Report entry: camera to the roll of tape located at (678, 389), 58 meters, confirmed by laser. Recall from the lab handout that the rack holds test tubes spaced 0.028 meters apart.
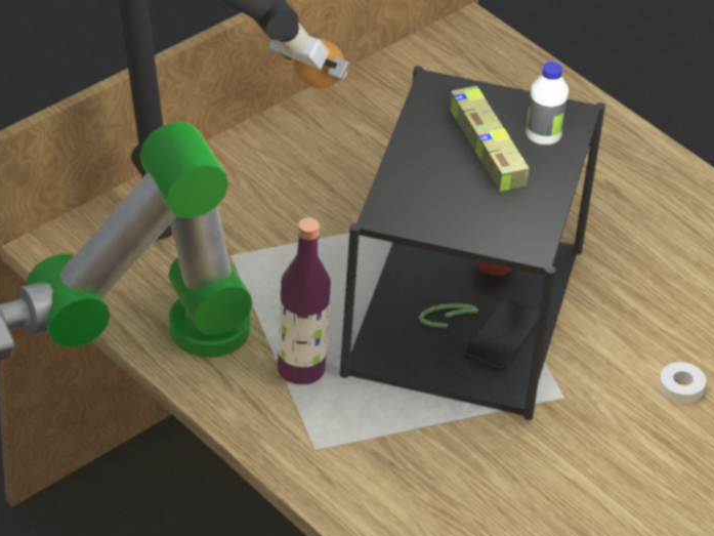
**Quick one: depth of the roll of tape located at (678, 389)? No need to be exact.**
About 3.8 meters, going by the photo. Is 58 meters a typo?

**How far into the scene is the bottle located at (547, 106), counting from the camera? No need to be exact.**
The depth is 3.7 meters.

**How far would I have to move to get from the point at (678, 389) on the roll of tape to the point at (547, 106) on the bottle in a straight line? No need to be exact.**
It comes to 0.5 meters.

